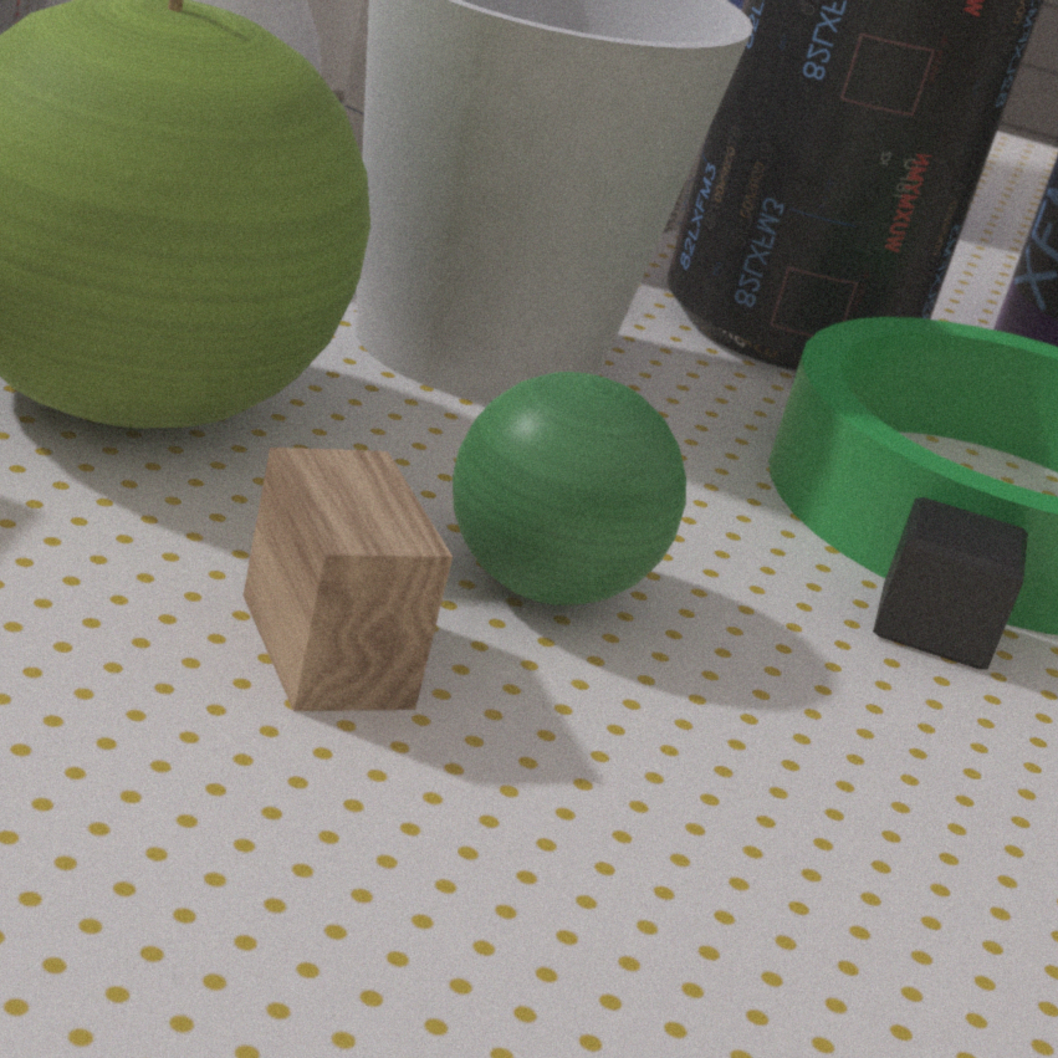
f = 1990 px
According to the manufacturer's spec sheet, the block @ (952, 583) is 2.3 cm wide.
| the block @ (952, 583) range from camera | 37.1 cm |
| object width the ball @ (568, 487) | 4.1 cm |
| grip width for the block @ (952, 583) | 2.3 cm |
